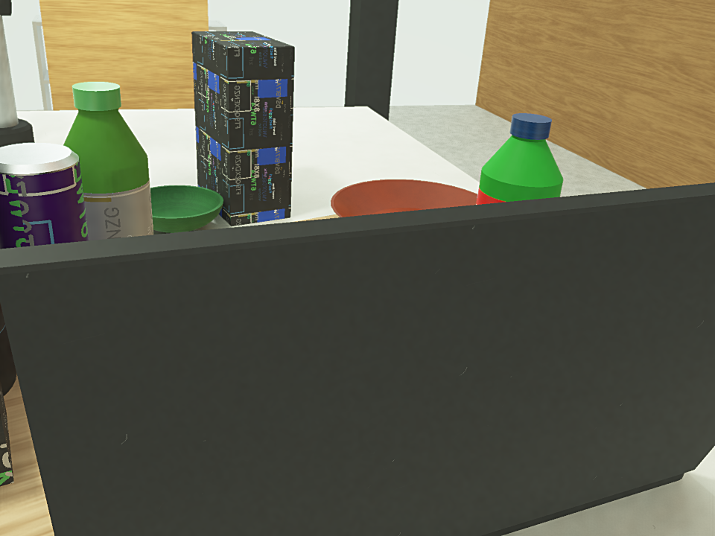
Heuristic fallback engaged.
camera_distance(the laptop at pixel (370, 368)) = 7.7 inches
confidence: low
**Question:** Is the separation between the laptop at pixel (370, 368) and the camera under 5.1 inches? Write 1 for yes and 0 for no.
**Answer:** 0

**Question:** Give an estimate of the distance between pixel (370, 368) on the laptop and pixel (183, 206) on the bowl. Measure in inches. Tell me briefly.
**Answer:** Around 20.6 inches.

